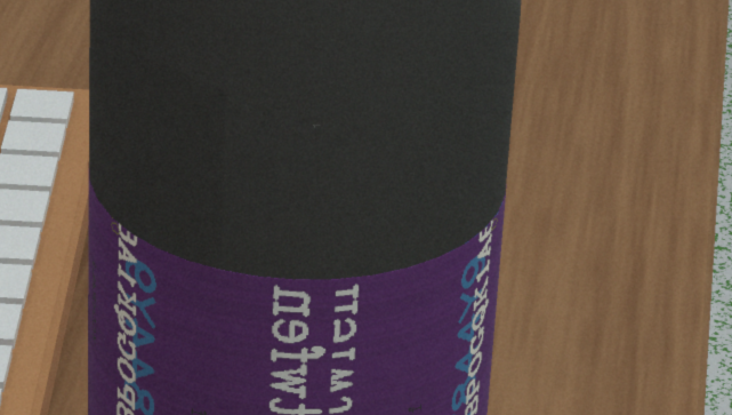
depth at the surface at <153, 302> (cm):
51.4
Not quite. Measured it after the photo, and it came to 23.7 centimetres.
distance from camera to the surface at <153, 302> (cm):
23.7
